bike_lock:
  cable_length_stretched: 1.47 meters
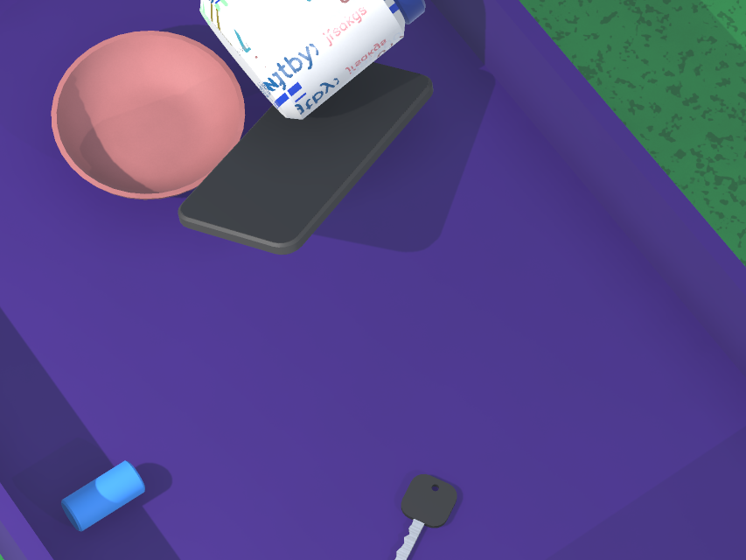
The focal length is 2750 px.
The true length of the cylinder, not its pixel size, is 0.04 meters.
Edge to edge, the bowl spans 0.1 meters.
